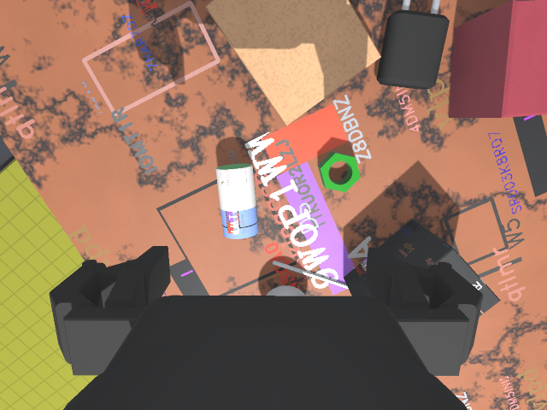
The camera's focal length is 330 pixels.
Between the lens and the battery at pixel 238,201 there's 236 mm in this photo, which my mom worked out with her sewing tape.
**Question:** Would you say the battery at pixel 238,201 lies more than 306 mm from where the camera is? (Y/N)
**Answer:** N

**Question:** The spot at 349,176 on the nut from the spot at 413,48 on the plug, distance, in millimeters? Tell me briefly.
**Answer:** 94 mm

